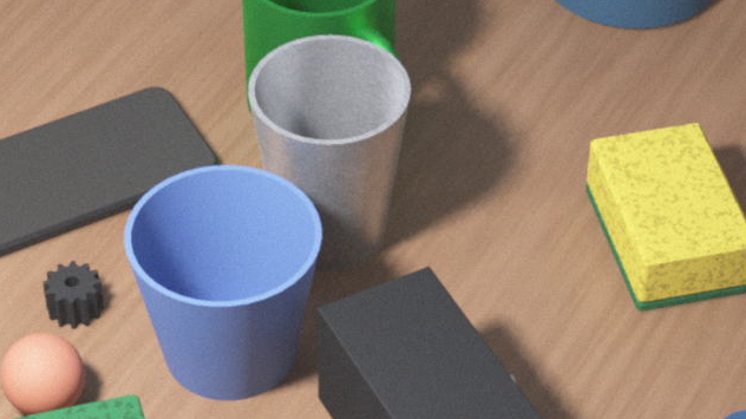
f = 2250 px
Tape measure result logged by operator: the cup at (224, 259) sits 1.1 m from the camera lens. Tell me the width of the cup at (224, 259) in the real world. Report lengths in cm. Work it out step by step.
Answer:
Distance ≈ 110.0 cm (as stated)
Edges: (129, 260), (307, 300)
Span in pixels = √((307 − 129)² + (300 − 260)²) = 182 px
Physical span = distance × span in pixels ÷ focal length = 110.0 × 182 ÷ 2250 = 8.9 cm
